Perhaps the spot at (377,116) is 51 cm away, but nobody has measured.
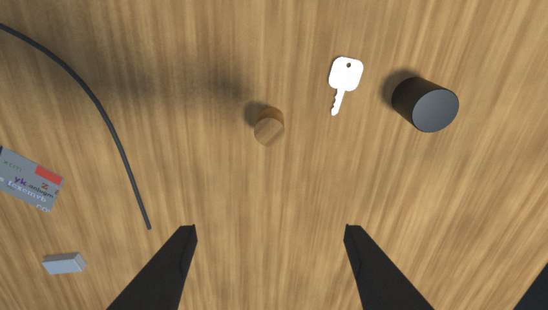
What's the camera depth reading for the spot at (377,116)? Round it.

Around 23 cm.

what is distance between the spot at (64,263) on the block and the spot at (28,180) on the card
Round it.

Approximately 10 cm.

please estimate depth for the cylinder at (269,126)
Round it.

21 cm from the camera.

